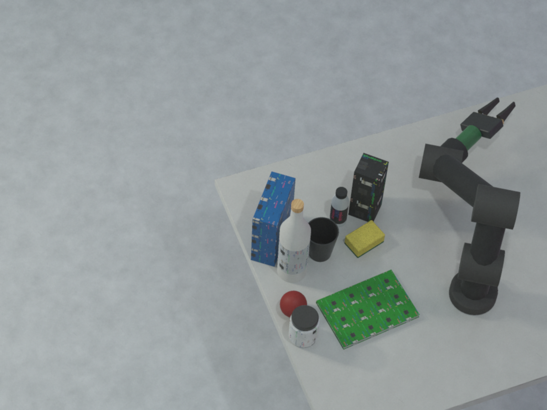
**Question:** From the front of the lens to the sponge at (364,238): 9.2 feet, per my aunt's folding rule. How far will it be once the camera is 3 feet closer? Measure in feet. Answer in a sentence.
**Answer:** It works out to 6.2 feet.

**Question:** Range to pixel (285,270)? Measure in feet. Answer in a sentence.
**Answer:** Along the camera's viewing axis, pixel (285,270) is 9 feet out.

